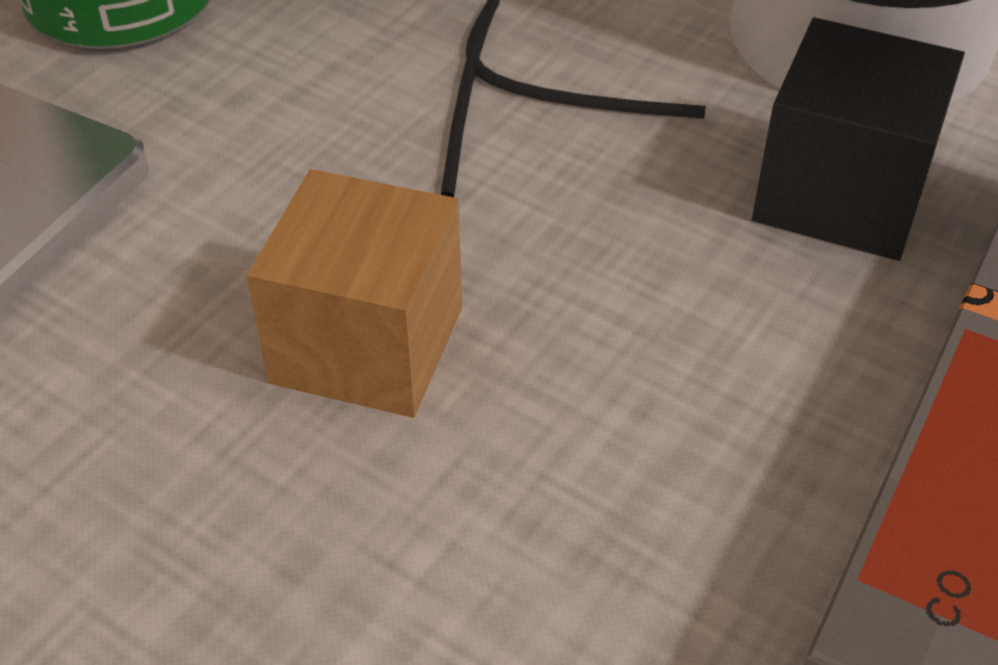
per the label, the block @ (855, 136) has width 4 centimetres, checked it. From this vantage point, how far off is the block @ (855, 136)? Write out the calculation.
True span ≈ 4.0 cm (from the question)
Opposite edges: (772, 112), (933, 156)
Apparent span = √((933 - 772)² + (156 - 112)²) = 167 px
Focal length ≈ 1340 px
Depth = focal length · true span / apparent span = 1340 · 4.0 / 167 = 32.1 cm
